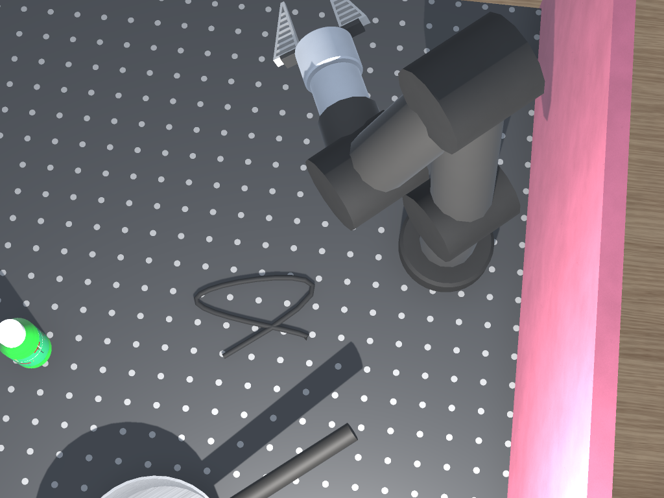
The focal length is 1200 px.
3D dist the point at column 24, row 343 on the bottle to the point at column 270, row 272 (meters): 0.304
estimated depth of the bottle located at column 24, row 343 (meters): 1.343
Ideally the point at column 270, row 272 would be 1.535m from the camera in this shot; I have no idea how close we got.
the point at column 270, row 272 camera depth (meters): 1.46
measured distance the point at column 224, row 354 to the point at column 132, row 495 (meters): 0.193
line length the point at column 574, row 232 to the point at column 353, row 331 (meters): 0.38
